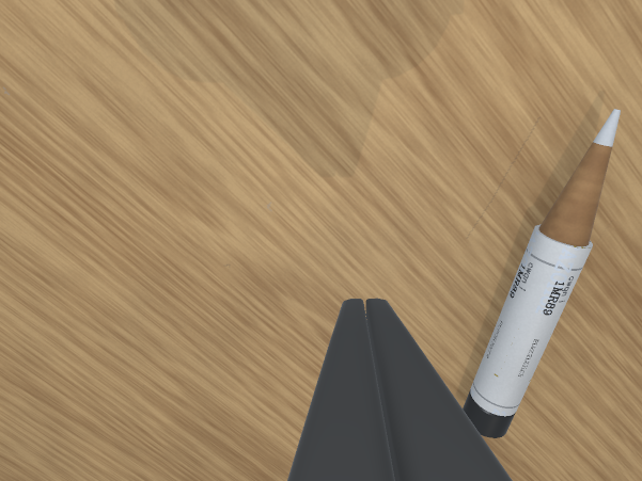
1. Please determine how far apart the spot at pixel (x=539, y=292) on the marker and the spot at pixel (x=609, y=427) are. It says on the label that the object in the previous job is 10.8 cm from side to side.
About 9.1 cm.
